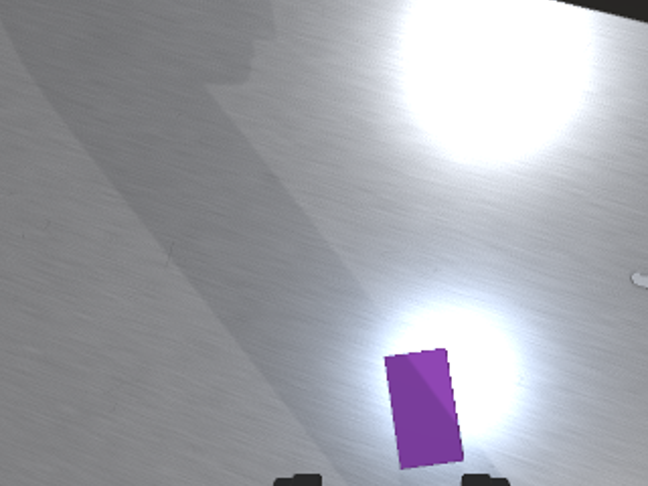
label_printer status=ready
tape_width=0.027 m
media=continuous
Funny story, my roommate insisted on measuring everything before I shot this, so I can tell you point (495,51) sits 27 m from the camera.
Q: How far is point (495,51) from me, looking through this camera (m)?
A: I think there's been a mix-up: it looks like 0.484 m, not 27 m.
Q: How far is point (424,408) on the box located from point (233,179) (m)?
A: 0.211 m
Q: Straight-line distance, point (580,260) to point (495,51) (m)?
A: 0.159 m
